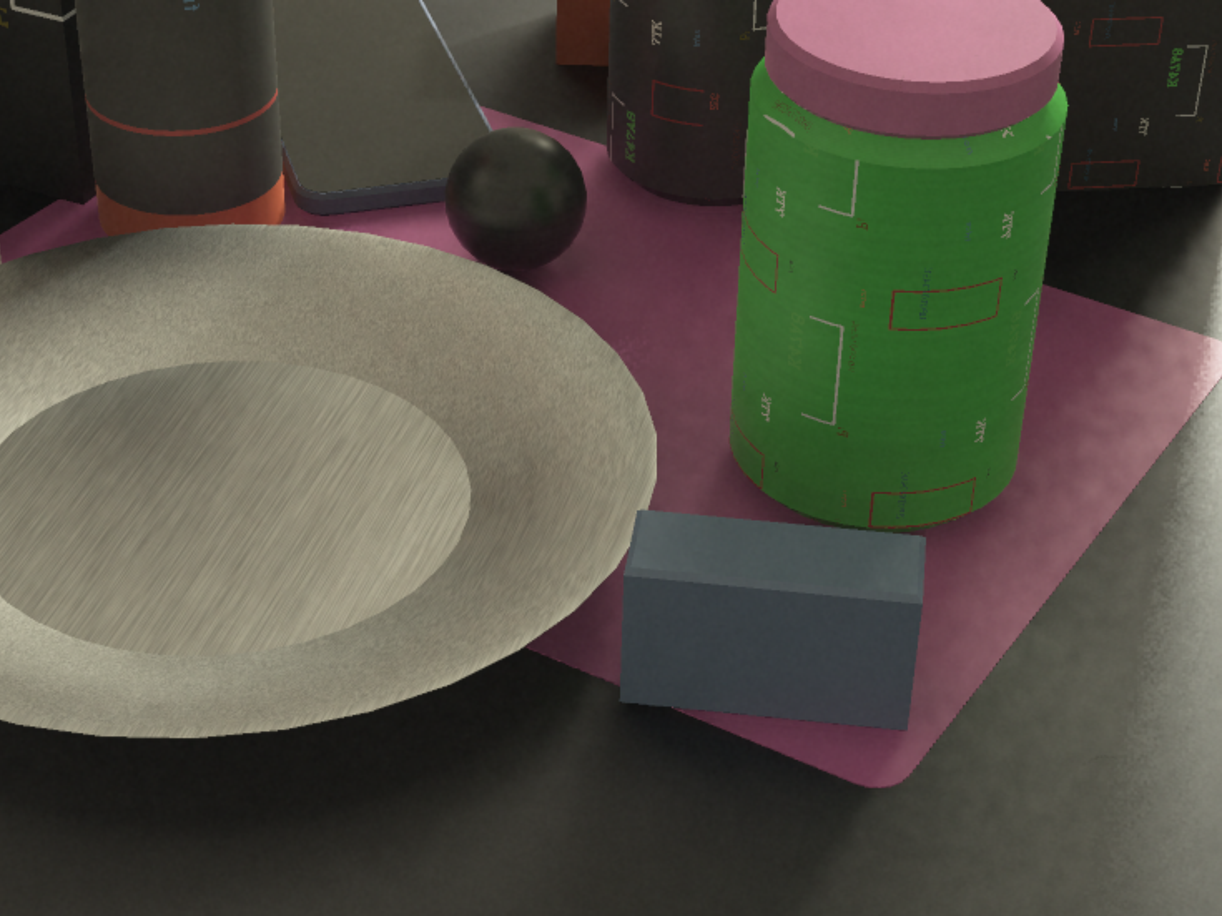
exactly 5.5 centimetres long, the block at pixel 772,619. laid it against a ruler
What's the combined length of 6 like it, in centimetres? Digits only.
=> 33
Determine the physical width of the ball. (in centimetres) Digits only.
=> 3.3
